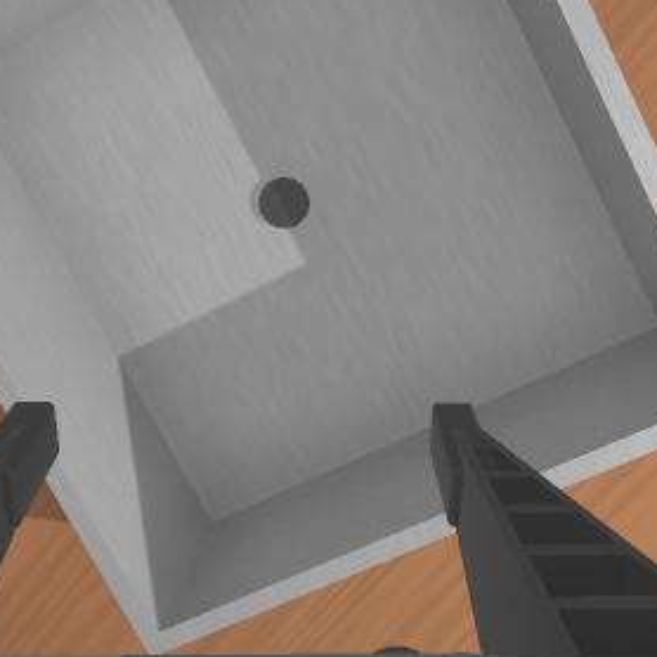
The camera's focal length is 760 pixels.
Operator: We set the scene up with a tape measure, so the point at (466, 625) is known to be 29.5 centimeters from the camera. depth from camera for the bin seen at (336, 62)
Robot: around 24.1 centimeters
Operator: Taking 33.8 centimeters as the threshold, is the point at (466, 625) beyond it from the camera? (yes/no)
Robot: no
